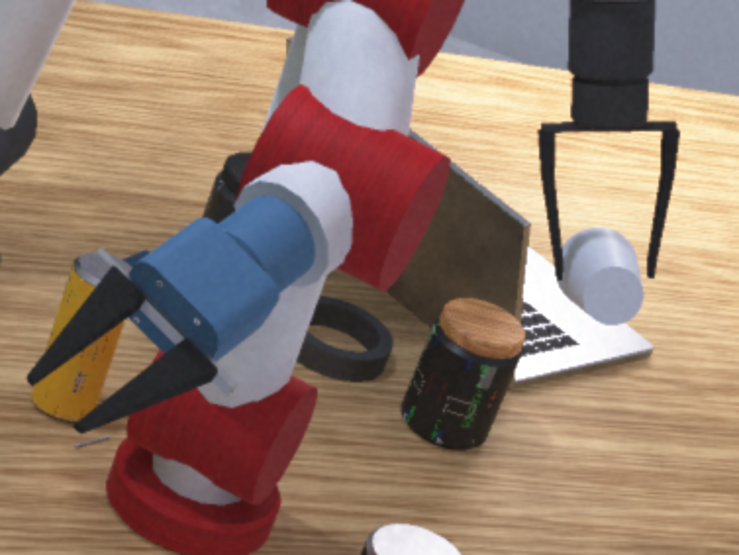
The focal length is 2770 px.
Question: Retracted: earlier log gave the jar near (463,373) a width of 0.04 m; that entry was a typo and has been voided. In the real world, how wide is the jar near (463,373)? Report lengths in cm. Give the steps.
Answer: Depth ≈ 236.2 cm
Edge pixels: (422, 357), (507, 392)
Size in the image = √((507 − 422)² + (392 − 357)²) = 92 px
Actual size = depth × size in the image / focal length = 236.2 × 92 / 2770 = 7.8 cm
